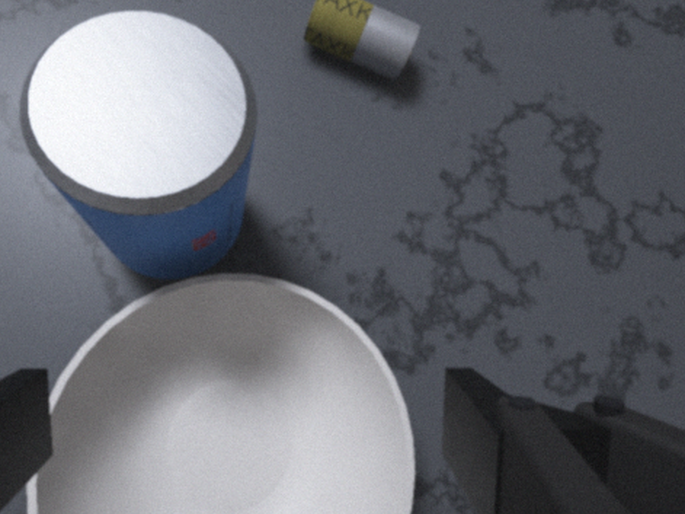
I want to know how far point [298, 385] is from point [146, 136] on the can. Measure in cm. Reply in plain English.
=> Estimated: 14.3 centimetres.
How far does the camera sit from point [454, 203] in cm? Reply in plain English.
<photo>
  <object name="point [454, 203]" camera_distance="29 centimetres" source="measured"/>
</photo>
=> That's 29 centimetres.
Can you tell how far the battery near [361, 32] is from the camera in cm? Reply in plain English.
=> 26.8 centimetres.
